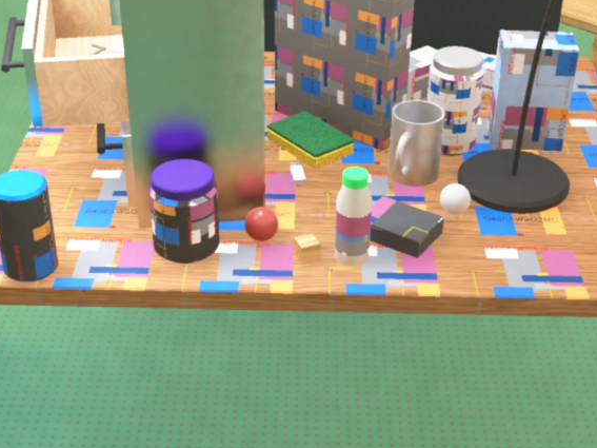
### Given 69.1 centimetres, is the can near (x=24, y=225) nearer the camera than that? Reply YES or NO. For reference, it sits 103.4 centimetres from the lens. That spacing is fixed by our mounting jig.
NO

